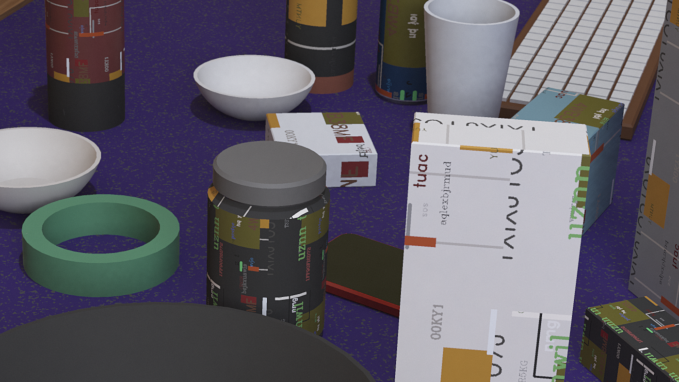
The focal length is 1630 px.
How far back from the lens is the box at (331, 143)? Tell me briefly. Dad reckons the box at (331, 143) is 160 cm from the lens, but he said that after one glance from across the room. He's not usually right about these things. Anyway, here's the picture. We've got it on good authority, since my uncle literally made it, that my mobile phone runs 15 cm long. Looks like 119.4 cm.
